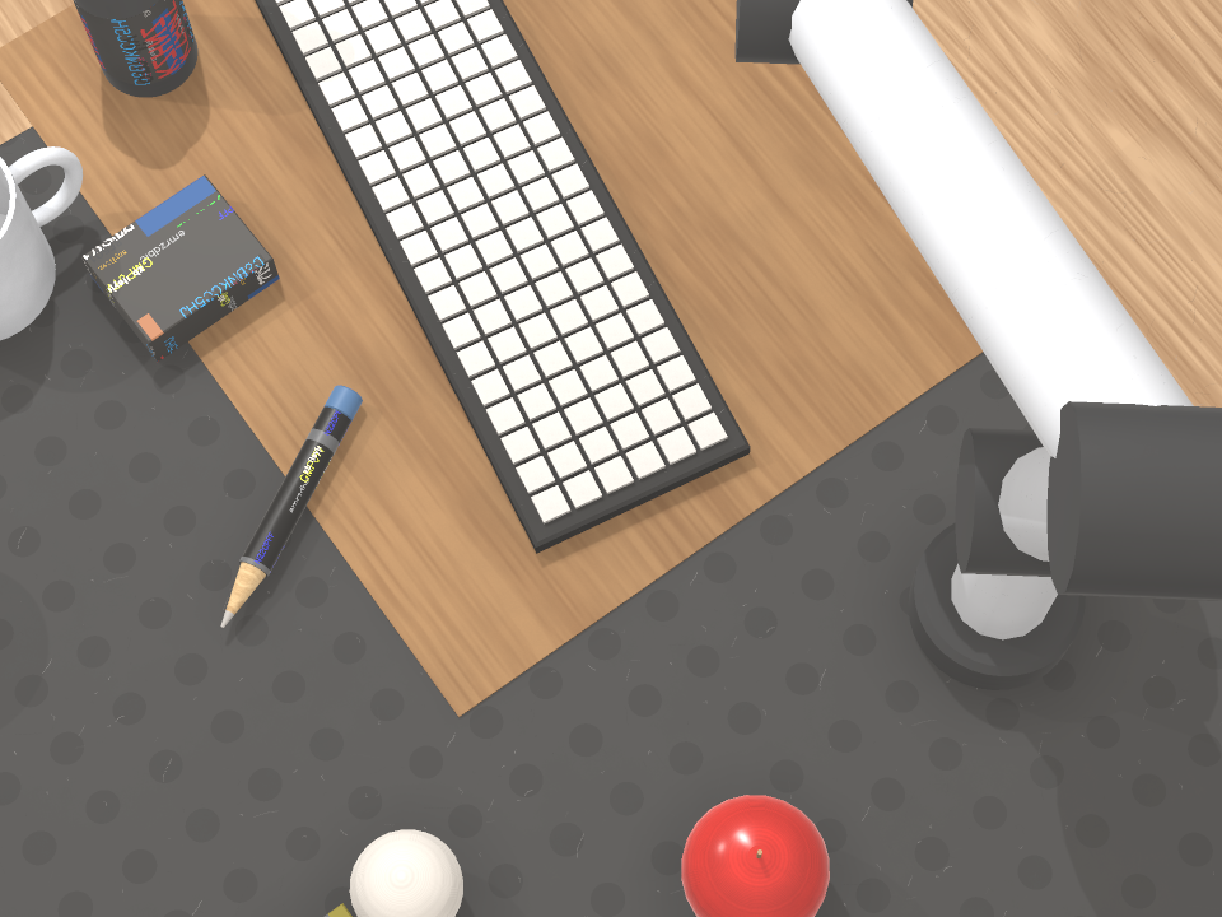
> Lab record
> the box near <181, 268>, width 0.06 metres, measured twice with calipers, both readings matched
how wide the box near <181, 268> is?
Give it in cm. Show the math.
Actual size = 6.0 cm, as given
There's nothing to calculate: the width is 6.0 cm.
